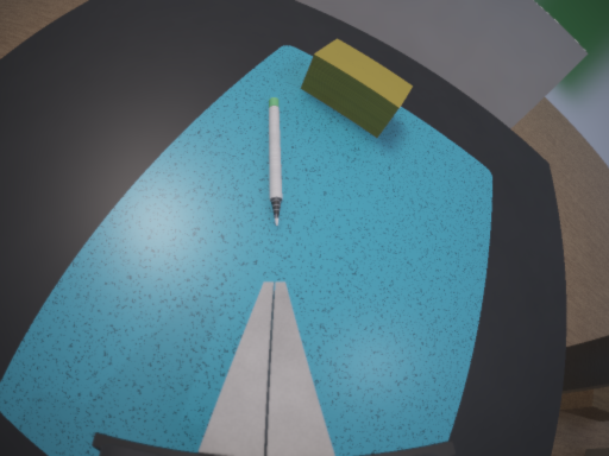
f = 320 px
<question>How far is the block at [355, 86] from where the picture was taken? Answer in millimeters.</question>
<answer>That's 260 millimetres.</answer>
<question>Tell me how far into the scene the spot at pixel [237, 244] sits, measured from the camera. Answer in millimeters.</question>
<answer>Approximately 205 millimetres.</answer>
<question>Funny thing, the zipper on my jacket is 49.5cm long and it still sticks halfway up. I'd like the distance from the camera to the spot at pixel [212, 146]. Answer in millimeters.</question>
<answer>Its depth is about 232 millimetres.</answer>
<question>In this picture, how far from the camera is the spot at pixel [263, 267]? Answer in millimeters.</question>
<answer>Around 204 millimetres.</answer>
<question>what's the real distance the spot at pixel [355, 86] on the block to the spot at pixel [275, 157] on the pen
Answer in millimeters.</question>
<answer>About 103 millimetres, straight-line.</answer>
